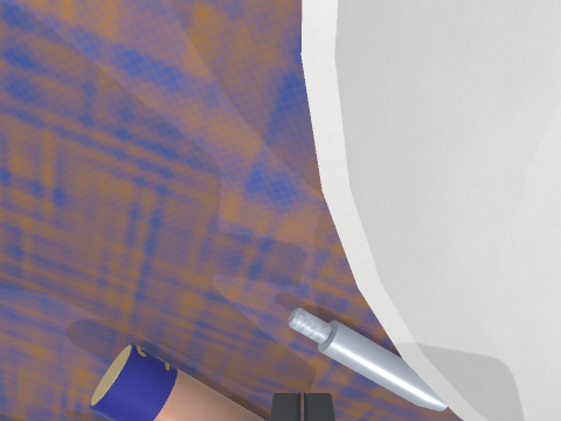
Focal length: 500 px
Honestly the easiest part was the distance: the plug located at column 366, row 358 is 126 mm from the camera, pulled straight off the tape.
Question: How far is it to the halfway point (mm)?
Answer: 63

